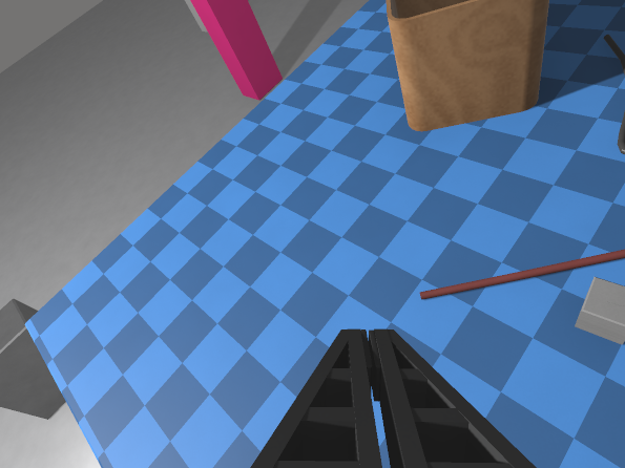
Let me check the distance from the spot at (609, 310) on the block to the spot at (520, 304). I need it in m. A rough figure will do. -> 0.04 m
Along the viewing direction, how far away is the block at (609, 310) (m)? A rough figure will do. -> 0.17 m
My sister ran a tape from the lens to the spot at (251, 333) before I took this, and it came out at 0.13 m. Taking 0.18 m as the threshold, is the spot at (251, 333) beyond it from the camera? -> no
